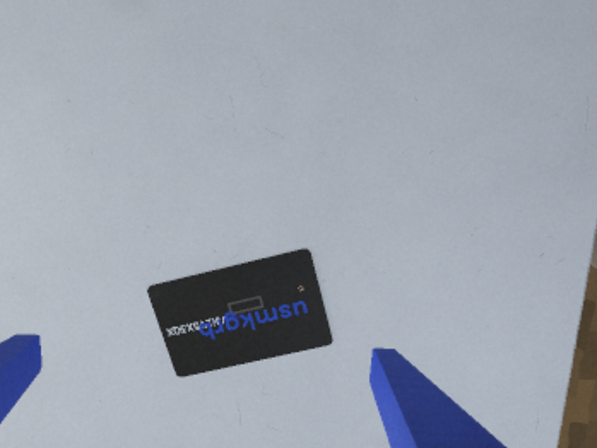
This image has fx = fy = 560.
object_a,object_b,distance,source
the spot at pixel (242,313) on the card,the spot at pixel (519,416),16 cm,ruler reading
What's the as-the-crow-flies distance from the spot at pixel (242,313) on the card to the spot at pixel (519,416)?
16 cm

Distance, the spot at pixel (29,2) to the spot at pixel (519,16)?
21.7 cm

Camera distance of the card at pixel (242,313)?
28.9 cm

